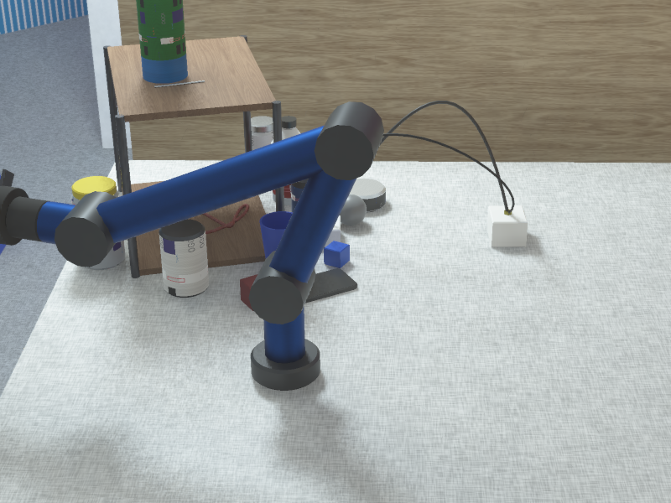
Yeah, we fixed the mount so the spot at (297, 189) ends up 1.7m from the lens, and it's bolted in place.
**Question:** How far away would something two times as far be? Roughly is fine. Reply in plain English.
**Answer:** Going by the figure you gave, it's 3.4m.

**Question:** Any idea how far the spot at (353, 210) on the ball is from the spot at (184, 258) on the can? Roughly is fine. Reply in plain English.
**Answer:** It comes to 0.3m.

